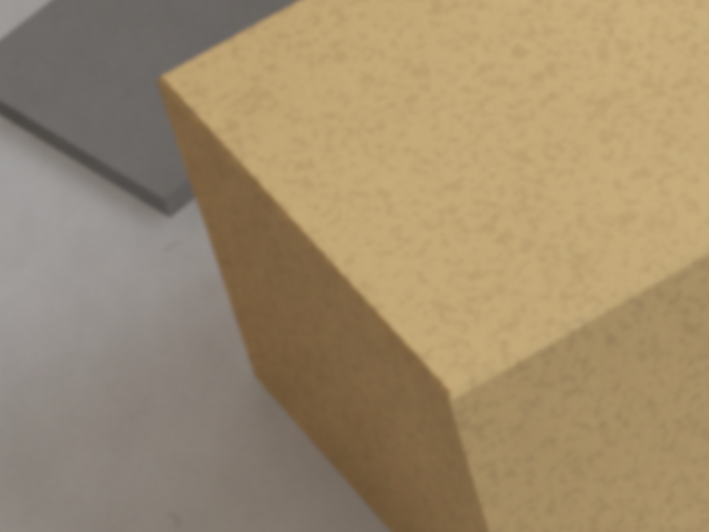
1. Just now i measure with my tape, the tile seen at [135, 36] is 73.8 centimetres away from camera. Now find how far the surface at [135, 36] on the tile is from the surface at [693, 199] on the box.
13.2 centimetres
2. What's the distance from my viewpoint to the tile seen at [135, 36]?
73.8 centimetres
